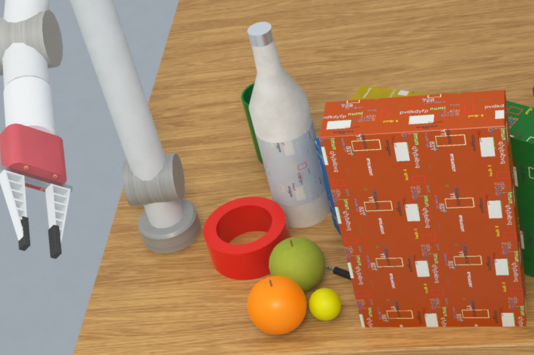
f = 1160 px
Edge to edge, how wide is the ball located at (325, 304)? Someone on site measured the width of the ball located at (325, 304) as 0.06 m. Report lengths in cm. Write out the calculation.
True size = 6.0 cm (as stated)
Answer: 6.0 cm
